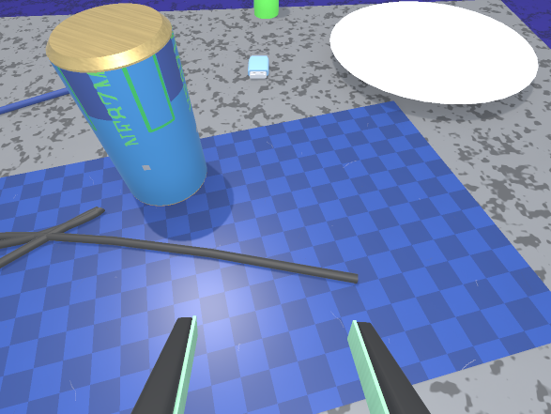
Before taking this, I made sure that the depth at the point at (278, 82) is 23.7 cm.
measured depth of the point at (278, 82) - 23.7 cm
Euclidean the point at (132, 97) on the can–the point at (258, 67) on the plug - 15.1 cm
